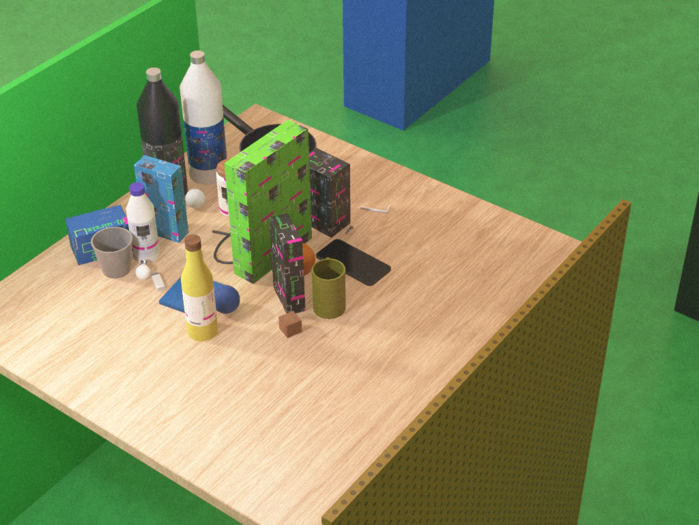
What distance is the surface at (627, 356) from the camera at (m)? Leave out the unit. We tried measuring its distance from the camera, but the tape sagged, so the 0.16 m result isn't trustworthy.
3.74
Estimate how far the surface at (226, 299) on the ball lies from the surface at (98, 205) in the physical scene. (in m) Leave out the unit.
0.71
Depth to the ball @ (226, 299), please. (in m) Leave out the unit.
2.52
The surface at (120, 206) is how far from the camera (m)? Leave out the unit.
2.7
